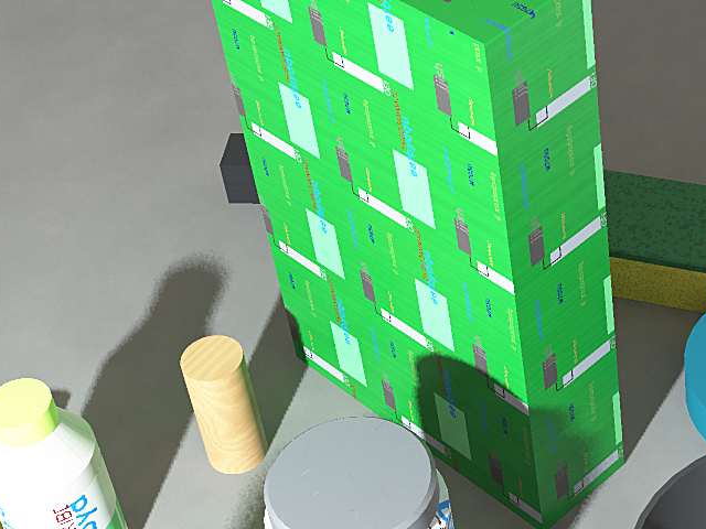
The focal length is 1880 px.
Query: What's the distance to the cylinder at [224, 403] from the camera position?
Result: 901 mm
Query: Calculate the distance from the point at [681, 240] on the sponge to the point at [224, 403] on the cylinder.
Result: 249 mm
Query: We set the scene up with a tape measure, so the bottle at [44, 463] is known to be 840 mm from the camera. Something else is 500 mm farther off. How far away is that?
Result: 1340 mm
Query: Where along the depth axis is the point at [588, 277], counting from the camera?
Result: 807 mm
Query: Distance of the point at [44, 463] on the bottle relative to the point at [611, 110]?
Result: 428 mm
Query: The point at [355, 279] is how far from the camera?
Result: 881 mm
